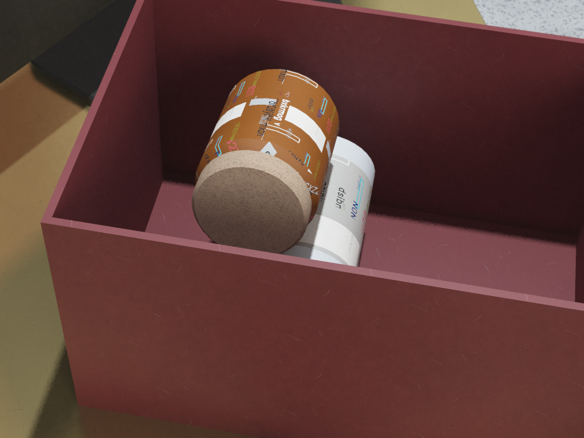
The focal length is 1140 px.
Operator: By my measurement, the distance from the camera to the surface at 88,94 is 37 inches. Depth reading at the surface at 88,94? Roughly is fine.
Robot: 37 inches
